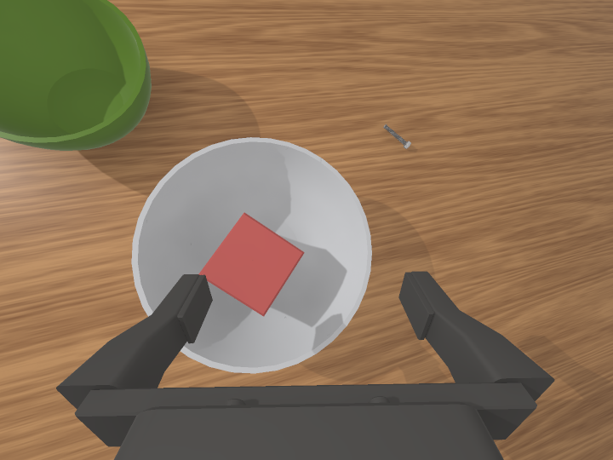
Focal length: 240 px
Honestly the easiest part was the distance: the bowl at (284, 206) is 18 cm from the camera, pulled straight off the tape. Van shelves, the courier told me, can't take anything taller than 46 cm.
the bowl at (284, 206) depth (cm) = 18
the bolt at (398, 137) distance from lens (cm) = 21
